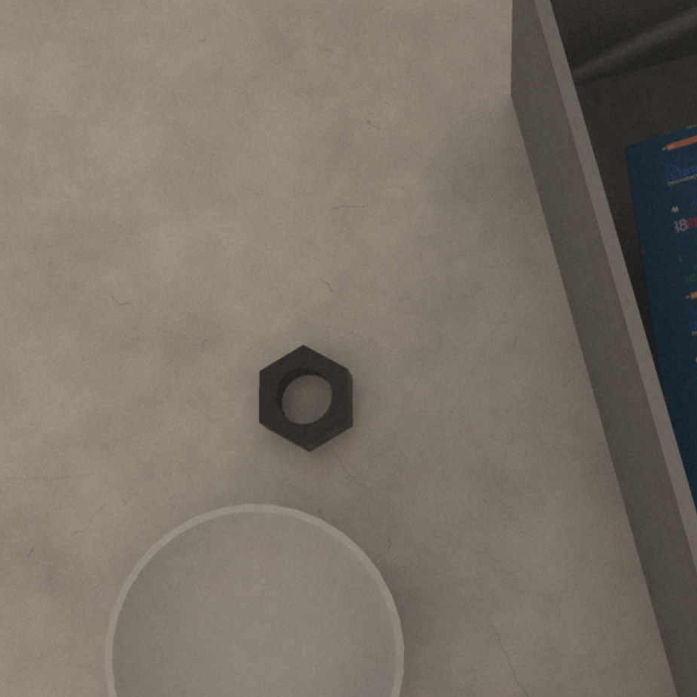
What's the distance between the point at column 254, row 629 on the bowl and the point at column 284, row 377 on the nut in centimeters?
Looks like 10.9 centimetres.

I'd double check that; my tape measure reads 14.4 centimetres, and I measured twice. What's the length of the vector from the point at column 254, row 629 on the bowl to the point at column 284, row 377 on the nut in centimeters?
14.4 centimetres, as you mentioned.

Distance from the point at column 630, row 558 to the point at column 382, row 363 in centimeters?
It comes to 17.9 centimetres.

